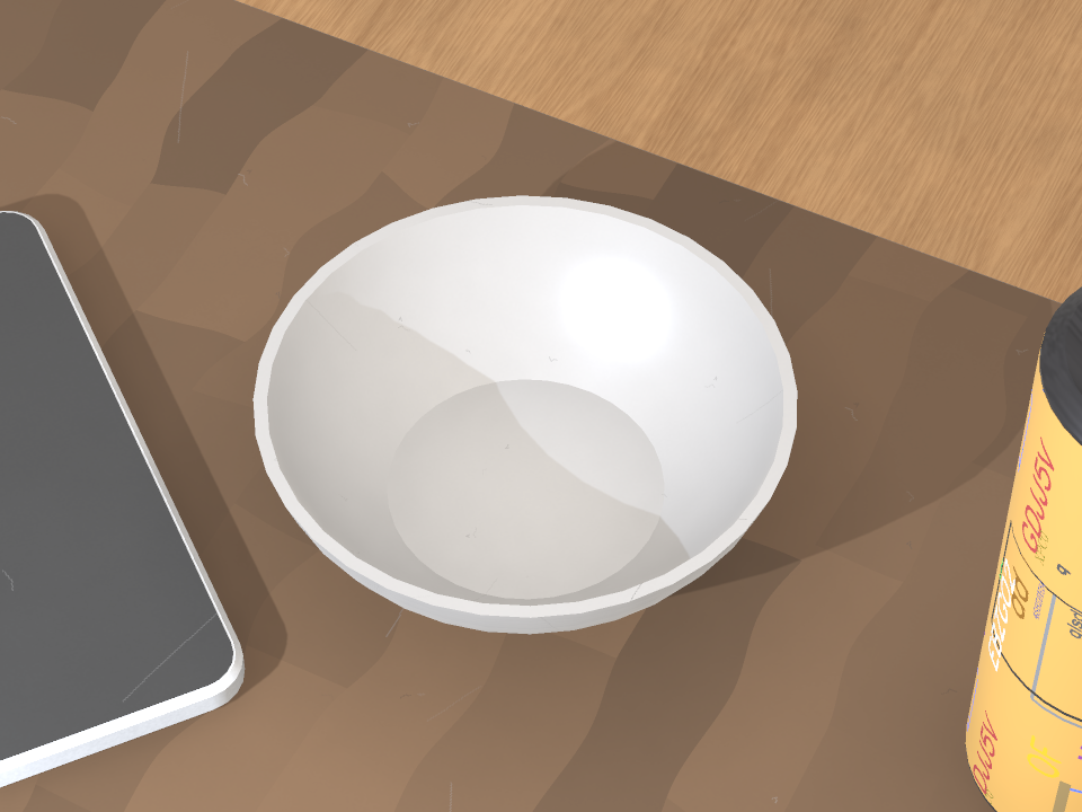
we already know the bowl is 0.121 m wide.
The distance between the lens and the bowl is 0.743 m.
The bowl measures 0.121 m across.
